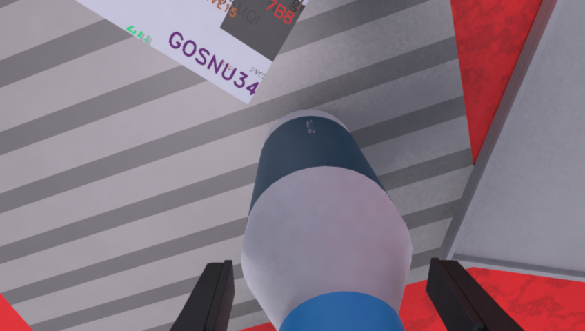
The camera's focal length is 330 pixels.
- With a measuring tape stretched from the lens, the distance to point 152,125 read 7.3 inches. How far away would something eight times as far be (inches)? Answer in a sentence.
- It works out to 58.4 inches.
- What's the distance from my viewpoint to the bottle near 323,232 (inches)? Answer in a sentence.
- Measured from the camera, the bottle near 323,232 is 3.4 inches away.
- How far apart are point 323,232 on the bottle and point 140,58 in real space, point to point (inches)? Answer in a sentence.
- From point 323,232 on the bottle to point 140,58 it is 5.6 inches.
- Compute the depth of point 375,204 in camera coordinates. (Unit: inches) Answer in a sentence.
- Point 375,204 is at a depth of 3.7 inches.
